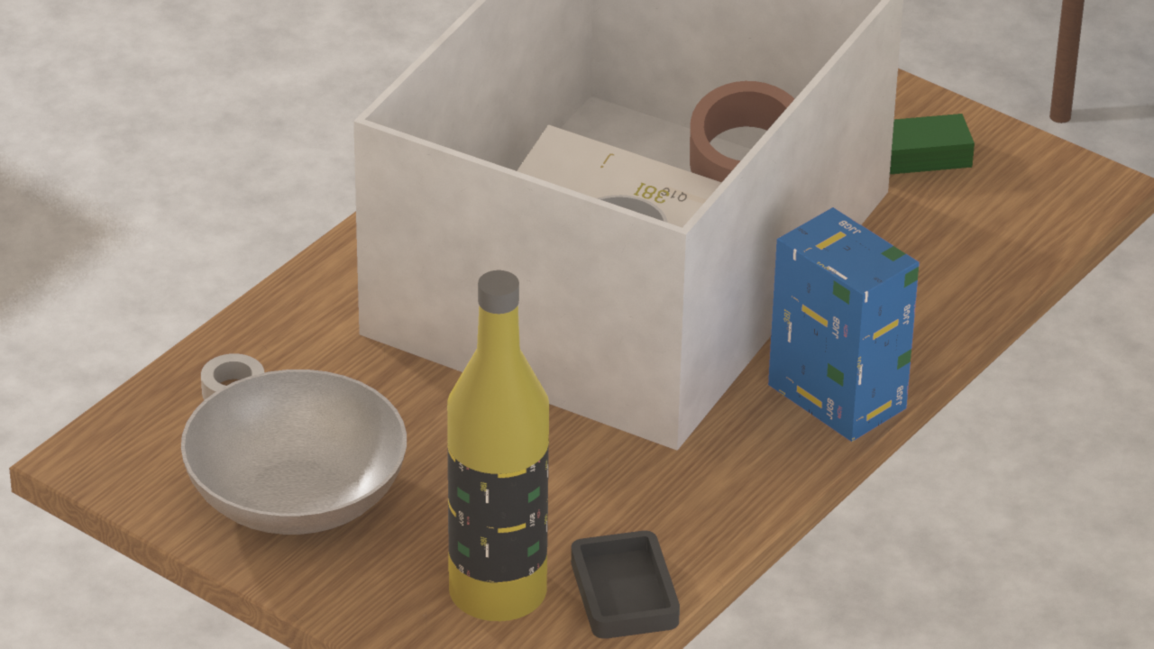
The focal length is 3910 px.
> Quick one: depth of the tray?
Approx. 303 cm
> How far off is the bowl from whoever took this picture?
Approx. 315 cm
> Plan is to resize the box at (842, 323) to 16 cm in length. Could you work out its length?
Approx. 17 cm
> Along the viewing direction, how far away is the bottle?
Approx. 290 cm
